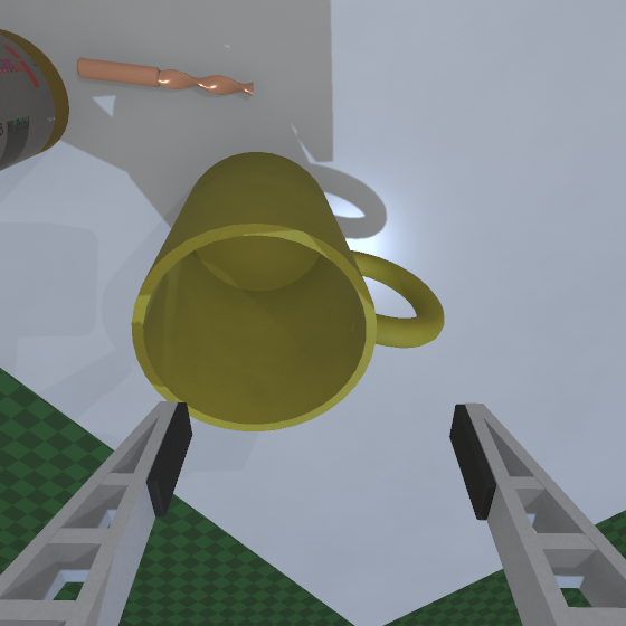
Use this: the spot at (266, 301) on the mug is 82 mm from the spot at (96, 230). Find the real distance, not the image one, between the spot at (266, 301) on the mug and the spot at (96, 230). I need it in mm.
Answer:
82 mm.
